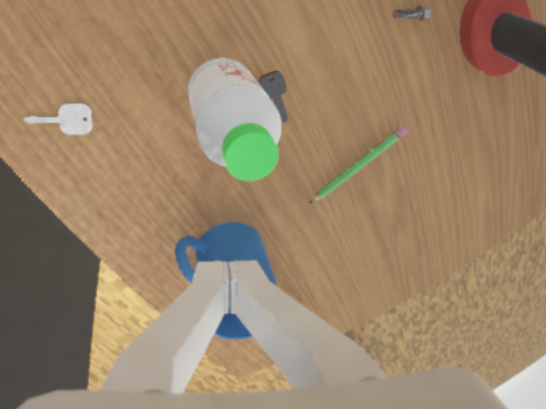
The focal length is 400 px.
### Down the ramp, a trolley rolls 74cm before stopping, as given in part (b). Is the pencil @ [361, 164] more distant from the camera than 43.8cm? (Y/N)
N

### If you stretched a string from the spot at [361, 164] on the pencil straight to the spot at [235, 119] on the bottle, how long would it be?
18.5cm

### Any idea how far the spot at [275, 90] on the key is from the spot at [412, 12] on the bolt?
13.6cm

